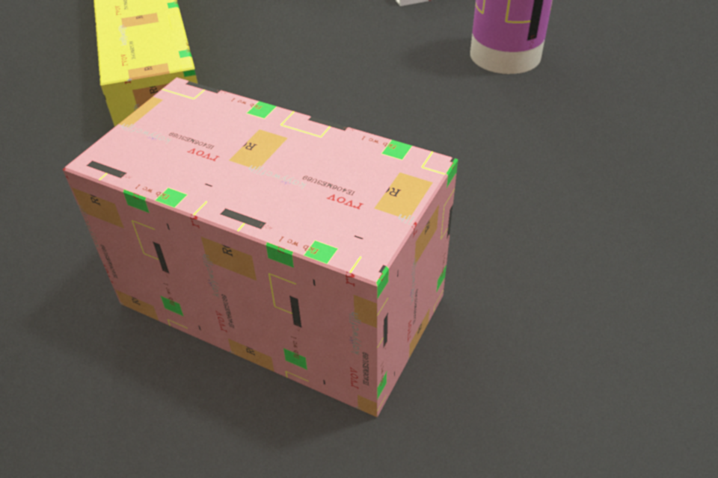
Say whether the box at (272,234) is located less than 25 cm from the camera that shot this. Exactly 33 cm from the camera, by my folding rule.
no
